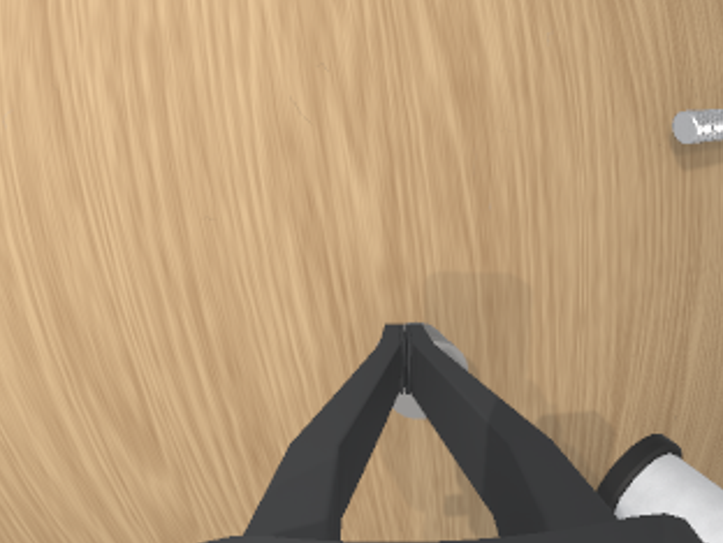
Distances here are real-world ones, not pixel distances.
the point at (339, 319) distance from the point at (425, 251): 49 millimetres.
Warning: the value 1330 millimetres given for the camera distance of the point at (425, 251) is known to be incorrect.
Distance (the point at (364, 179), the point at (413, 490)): 174 millimetres.
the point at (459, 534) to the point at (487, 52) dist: 285 millimetres.
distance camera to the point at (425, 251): 203 millimetres.
